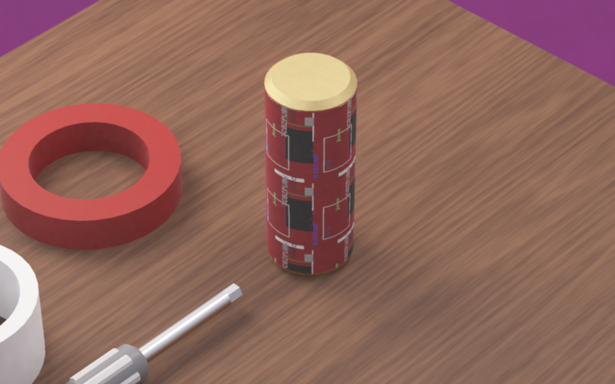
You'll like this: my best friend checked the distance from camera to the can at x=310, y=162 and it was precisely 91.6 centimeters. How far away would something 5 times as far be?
458 centimeters
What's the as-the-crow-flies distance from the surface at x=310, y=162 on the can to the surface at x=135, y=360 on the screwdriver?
11.9 centimeters
